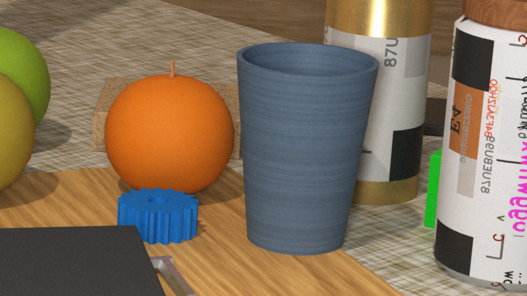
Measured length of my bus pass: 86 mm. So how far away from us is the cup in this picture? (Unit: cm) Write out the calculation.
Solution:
True size ≈ 11.9 cm
Opposite edges: (307, 42), (307, 255)
Apparent size = 255 − 42 = 213 px
Focal length ≈ 1510 px
Distance = focal length × true size ÷ apparent size = 1510 × 11.9 ÷ 213 = 84.4 cm
